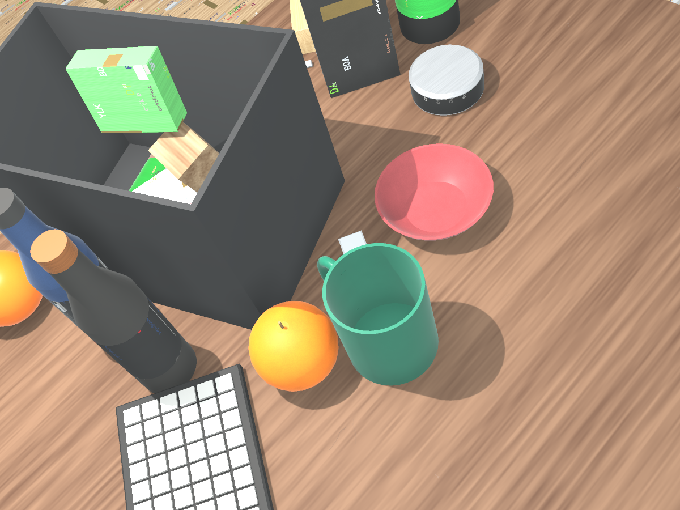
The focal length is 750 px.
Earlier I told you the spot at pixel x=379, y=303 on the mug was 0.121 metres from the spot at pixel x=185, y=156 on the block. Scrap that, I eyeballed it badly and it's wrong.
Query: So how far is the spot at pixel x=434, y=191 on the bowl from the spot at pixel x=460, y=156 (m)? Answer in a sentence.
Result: From the spot at pixel x=434, y=191 on the bowl to the spot at pixel x=460, y=156 it is 0.047 metres.
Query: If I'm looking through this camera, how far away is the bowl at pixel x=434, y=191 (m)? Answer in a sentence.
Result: The distance from the camera to the bowl at pixel x=434, y=191 is 0.806 metres.
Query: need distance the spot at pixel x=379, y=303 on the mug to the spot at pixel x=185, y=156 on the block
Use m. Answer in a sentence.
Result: The vector from the spot at pixel x=379, y=303 on the mug to the spot at pixel x=185, y=156 on the block has a length of 0.236 metres.
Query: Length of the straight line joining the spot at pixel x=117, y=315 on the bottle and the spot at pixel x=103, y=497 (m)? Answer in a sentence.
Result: The segment joining the spot at pixel x=117, y=315 on the bottle and the spot at pixel x=103, y=497 has a length of 0.196 metres.
